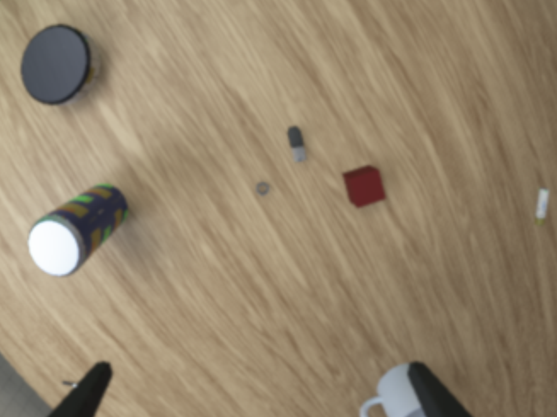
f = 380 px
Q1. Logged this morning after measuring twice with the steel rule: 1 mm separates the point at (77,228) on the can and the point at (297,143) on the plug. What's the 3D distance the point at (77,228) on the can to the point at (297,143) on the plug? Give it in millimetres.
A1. 1 mm can't be right. It looks like about 224 mm.

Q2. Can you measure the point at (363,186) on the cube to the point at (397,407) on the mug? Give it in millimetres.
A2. About 288 mm.

